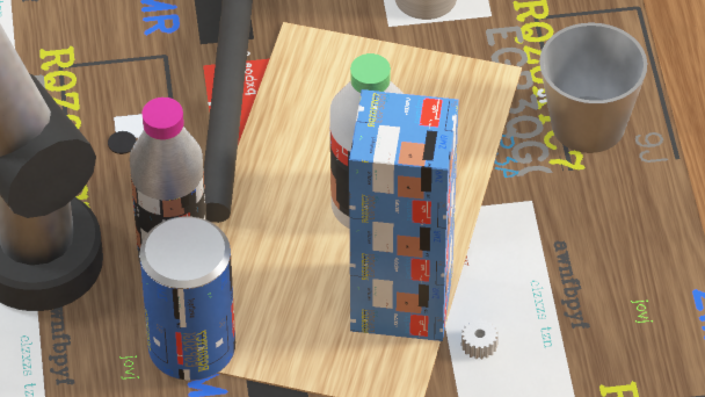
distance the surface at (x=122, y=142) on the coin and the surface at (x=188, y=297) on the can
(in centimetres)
Roughly 27 cm.
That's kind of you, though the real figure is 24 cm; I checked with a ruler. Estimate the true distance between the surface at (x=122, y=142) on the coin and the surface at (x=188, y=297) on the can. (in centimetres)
24 cm.
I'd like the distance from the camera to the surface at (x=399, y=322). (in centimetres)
Roughly 213 cm.
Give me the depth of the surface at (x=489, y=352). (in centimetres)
Roughly 214 cm.
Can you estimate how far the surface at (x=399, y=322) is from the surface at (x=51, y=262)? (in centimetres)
Roughly 24 cm.
